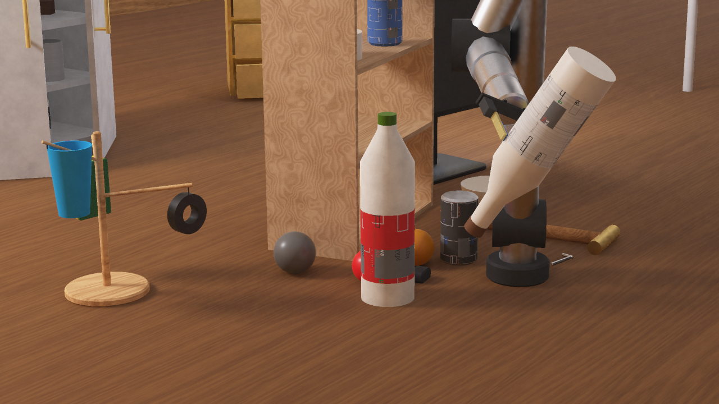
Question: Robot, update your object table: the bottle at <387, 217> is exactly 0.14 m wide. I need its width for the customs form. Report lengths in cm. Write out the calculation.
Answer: True size ≈ 14.0 cm (from the question)
So the width is 14.0 cm.
